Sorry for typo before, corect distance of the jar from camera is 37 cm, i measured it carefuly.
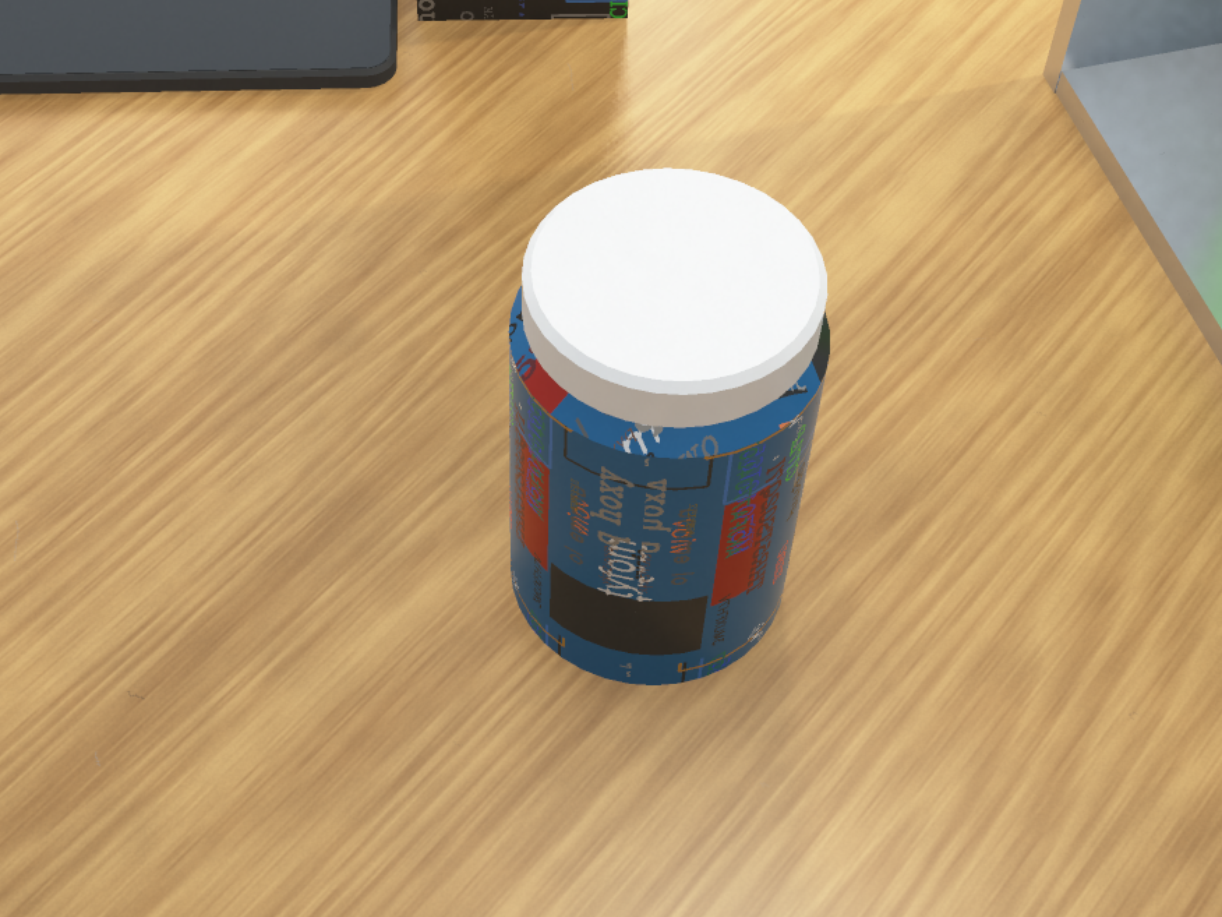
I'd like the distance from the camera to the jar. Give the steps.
Distance from the camera ≈ 37.0 cm (given)
No estimate is needed, so the answer is 37.0 cm.
